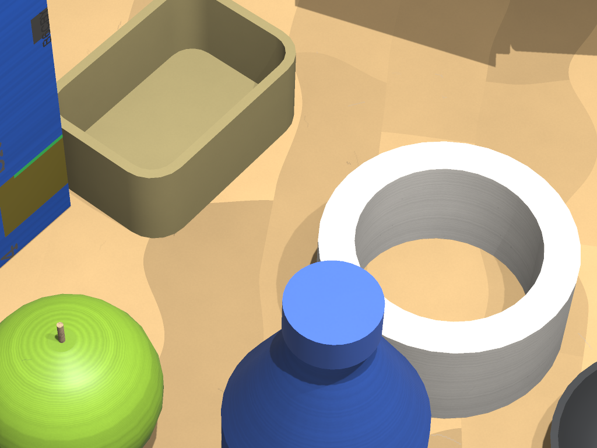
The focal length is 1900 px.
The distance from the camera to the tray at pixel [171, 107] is 86 centimetres.
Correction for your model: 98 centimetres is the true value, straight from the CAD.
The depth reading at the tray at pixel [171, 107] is 98 centimetres.
